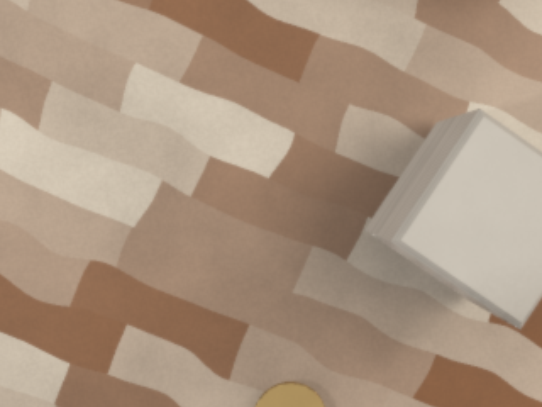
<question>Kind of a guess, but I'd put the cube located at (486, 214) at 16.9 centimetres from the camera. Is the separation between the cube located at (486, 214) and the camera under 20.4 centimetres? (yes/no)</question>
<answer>yes</answer>
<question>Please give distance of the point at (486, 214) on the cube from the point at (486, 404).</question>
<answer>6.7 centimetres</answer>
